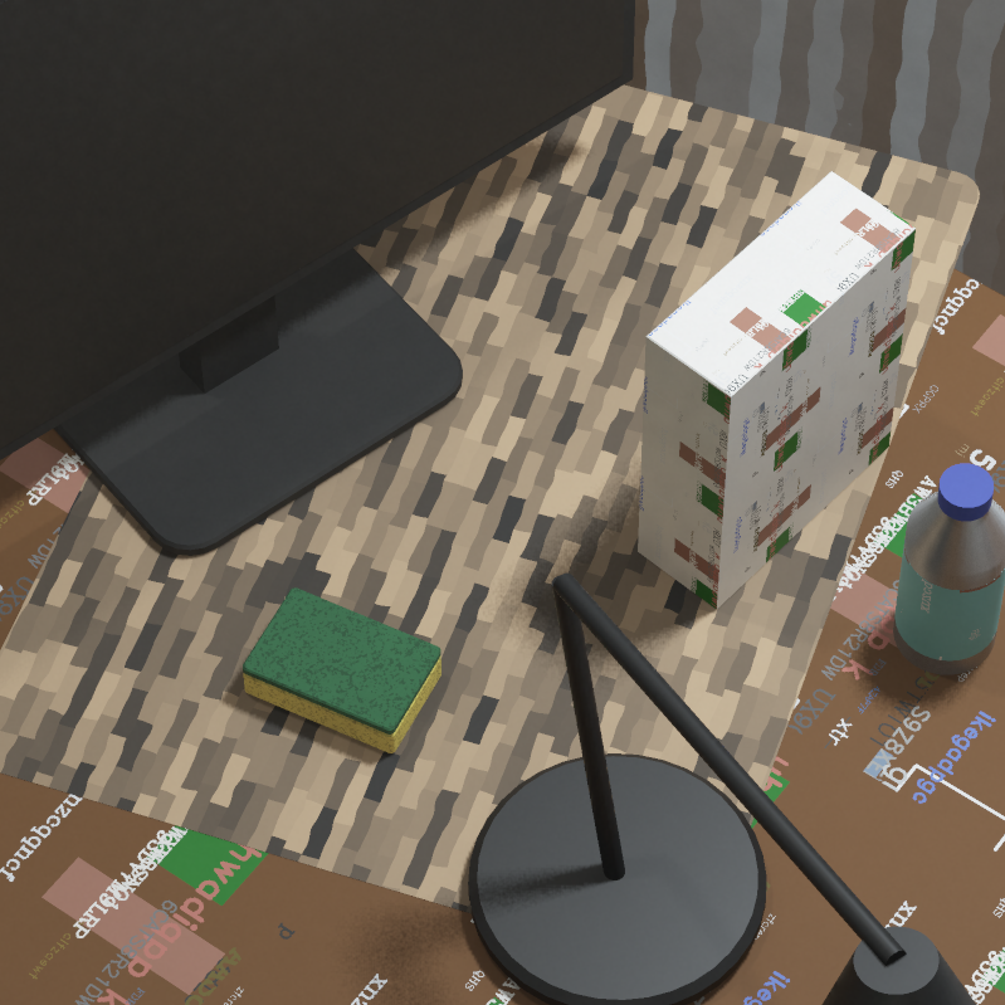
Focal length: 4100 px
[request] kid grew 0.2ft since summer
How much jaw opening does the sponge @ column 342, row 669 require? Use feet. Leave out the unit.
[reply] 0.2
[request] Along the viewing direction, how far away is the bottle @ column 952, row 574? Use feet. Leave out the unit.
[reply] 7.4
